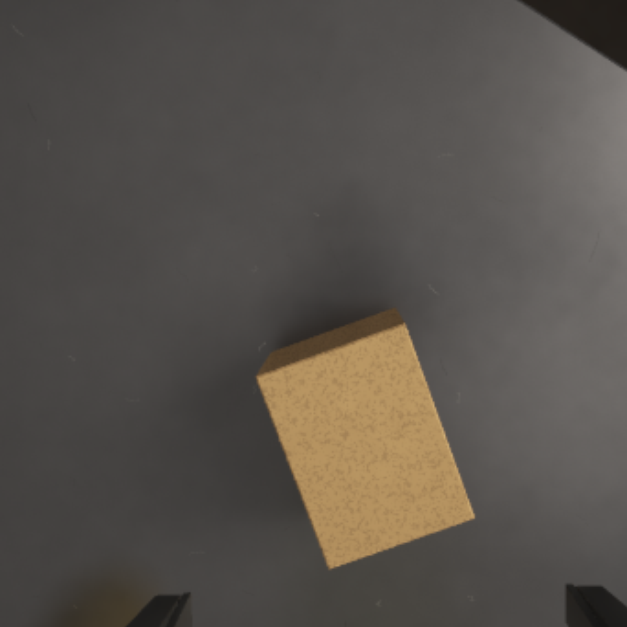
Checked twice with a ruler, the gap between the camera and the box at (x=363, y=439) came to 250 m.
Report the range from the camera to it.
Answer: I think there's been a mix-up: it looks like 254 mm, not 250 m.
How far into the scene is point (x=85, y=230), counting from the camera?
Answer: 301 mm
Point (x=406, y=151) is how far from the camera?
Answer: 287 mm
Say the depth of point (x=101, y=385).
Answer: 311 mm
